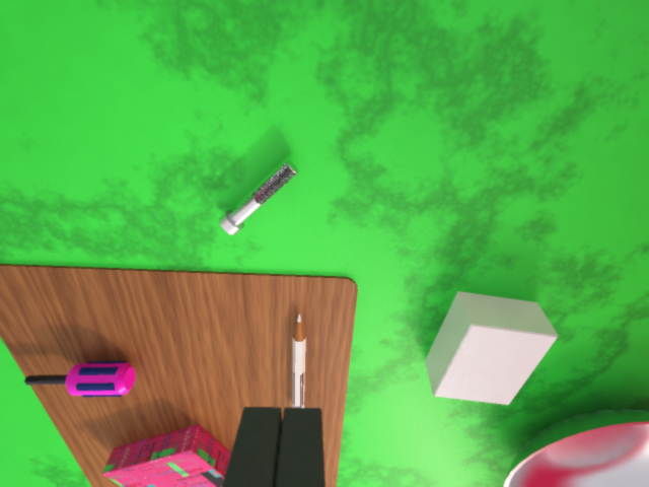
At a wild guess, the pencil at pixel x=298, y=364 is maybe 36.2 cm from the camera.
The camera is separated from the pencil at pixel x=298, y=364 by 26.6 cm.
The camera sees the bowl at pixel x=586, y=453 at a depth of 33.4 cm.
